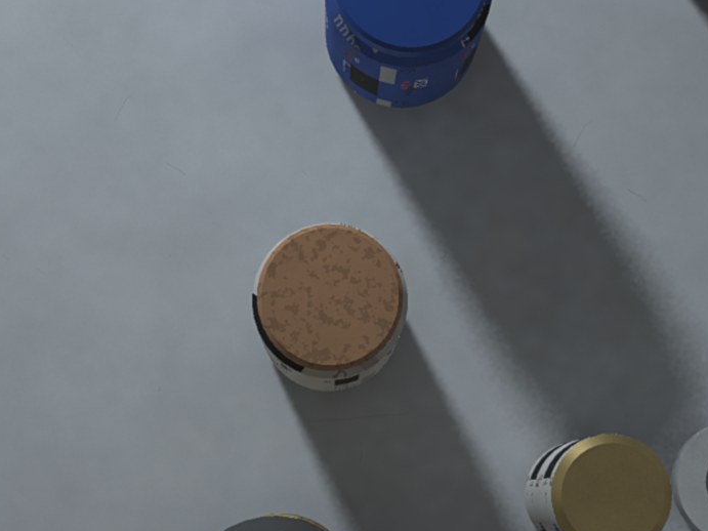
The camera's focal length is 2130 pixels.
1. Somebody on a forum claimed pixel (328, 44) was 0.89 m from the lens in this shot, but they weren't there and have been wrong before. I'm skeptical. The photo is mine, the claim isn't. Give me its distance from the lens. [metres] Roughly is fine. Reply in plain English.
It's roughly 1.06 m from the lens.
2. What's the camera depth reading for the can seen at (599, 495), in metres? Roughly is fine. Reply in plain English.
Somewhere near 0.93 m.
